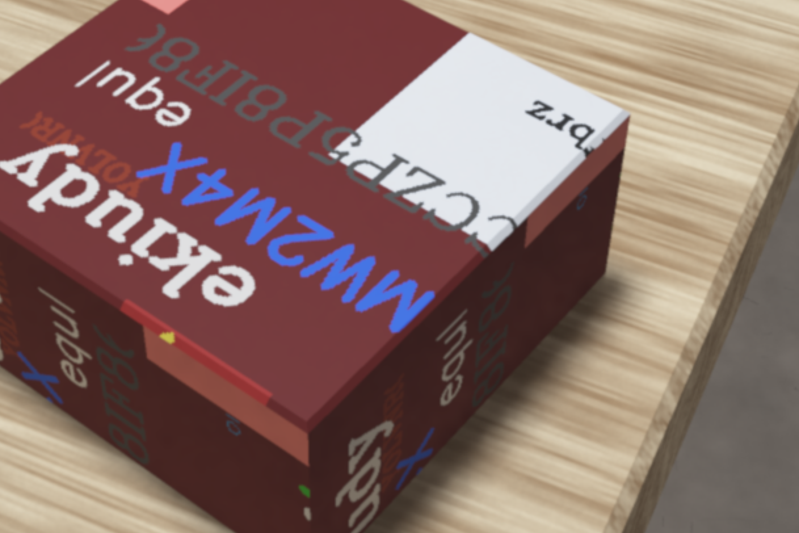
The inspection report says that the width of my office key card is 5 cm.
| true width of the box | 8 cm. |
